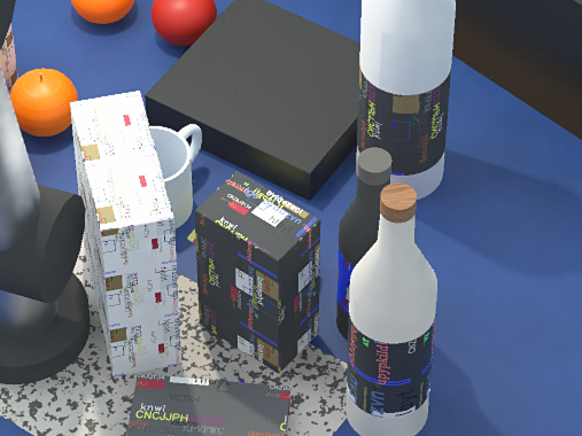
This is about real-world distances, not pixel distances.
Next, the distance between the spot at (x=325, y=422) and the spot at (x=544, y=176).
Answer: 38 centimeters.
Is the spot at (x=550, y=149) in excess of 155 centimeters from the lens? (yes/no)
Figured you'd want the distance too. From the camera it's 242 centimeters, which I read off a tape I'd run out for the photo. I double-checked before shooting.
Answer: Yes.
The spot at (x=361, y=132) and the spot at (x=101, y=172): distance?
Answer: 33 centimeters.
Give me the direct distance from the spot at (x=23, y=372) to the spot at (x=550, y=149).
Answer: 59 centimeters.
